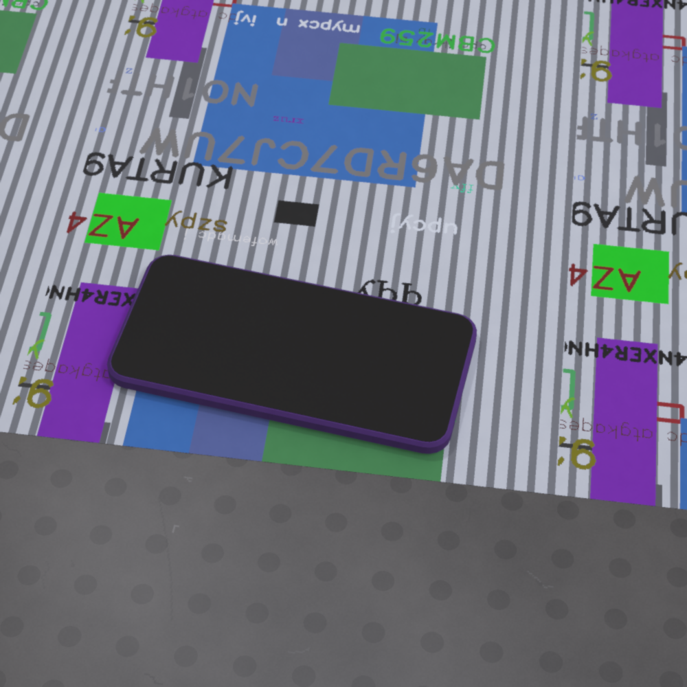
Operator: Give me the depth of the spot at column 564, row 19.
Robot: 35.7in
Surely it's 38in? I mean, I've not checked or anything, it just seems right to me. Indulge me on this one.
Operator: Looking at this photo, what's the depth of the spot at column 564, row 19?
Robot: 35.7in
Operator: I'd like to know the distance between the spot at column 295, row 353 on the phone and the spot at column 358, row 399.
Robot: 1.5in
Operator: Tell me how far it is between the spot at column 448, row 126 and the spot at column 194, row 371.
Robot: 8in
